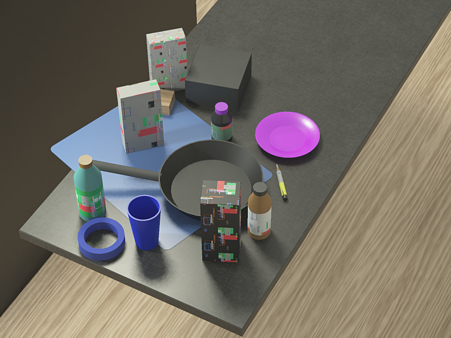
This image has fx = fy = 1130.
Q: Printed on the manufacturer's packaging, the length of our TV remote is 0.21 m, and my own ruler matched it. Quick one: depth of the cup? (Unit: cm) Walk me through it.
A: Actual size ≈ 12.2 cm
Endpoints: (140, 248), (144, 195)
Size in the image = √((144 − 140)² + (248 − 195)²) = 53 px
Depth = focal length × actual size ÷ size in the image = 1130 × 12.2 ÷ 53 = 260.1 cm
